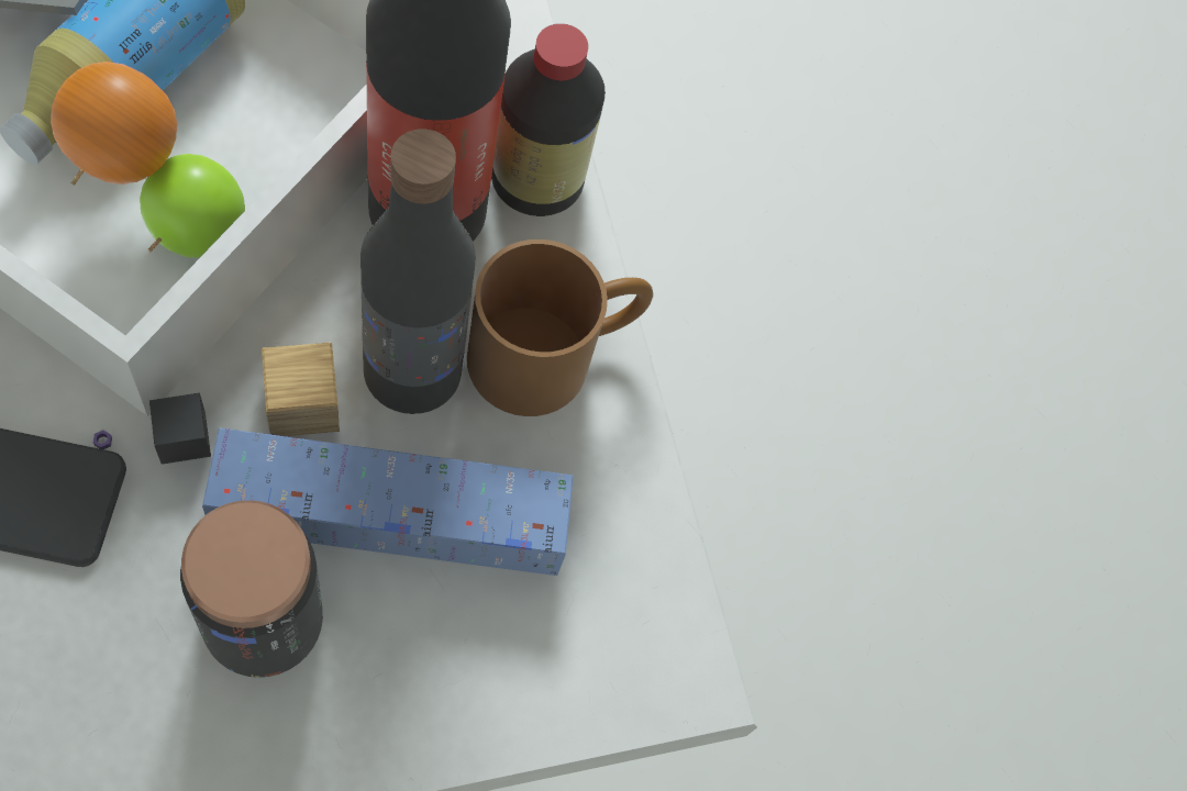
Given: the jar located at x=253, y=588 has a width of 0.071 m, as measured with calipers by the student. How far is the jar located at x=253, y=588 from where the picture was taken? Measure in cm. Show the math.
True span = 7.1 cm (your figure)
Endpoints: (185, 598), (318, 579)
Span in pixels = √((318 - 185)² + (598 - 579)²) = 134 px
Focal length ≈ 1420 px
Depth = focal length × true span / span in pixels = 1420 × 7.1 / 134 = 75.2 cm
